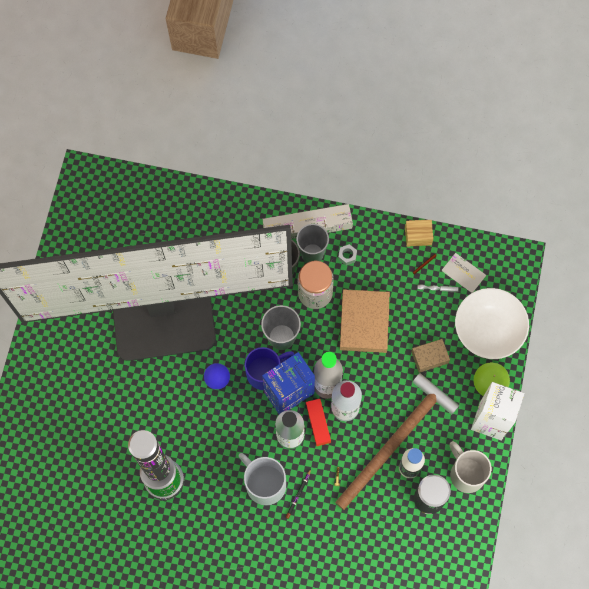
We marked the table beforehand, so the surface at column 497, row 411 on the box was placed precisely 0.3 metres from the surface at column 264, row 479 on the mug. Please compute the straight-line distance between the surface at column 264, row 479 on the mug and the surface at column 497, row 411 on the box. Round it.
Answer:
0.3 metres
